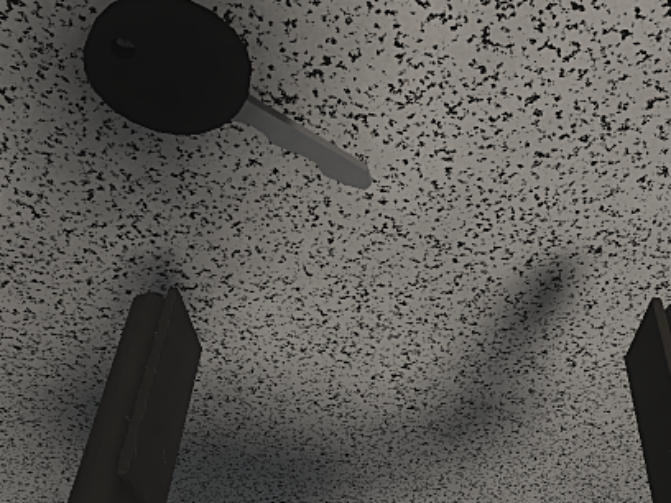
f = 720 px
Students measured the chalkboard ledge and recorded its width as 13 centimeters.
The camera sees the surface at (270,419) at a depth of 22.5 centimeters.
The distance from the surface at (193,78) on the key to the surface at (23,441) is 16.5 centimeters.
